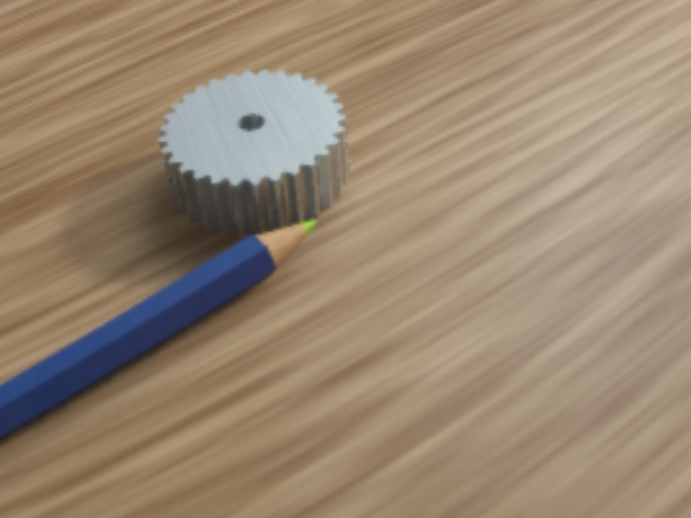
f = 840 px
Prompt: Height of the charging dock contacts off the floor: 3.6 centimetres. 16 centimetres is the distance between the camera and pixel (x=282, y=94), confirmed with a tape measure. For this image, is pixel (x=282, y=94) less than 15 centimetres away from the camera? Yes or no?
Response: No

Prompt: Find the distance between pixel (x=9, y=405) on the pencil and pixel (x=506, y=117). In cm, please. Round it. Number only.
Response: 11

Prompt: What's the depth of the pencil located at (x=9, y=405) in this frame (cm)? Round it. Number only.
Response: 12

